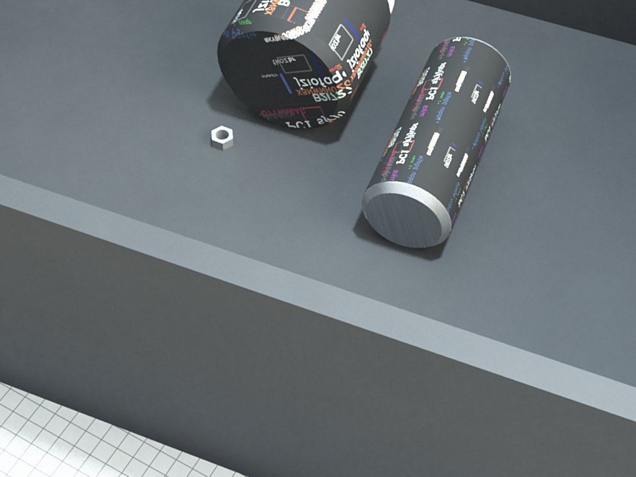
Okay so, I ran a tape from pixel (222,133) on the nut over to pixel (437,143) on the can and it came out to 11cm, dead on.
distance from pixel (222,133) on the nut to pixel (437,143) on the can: 11cm
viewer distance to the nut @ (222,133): 52.3cm
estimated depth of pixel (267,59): 49.3cm
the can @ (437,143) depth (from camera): 47.1cm
